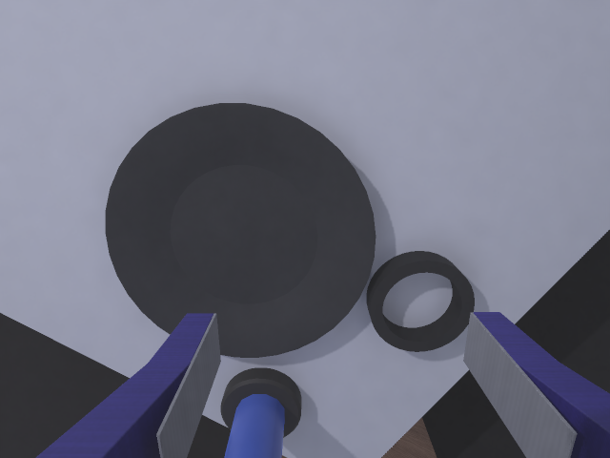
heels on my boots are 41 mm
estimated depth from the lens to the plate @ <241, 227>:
338 mm
